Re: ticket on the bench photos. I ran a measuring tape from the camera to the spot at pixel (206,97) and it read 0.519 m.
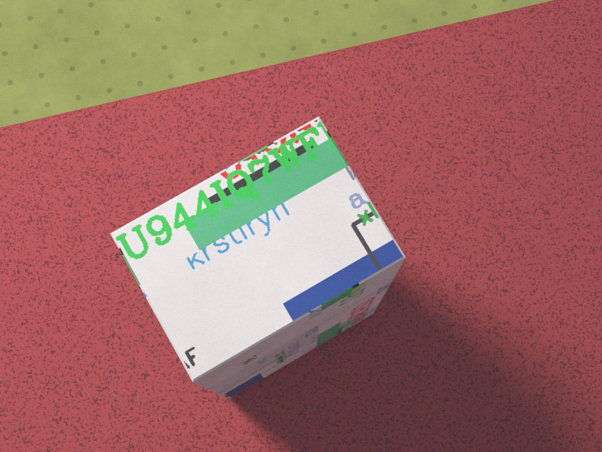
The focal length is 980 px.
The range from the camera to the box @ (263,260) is 0.336 m.
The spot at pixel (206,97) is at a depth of 0.519 m.
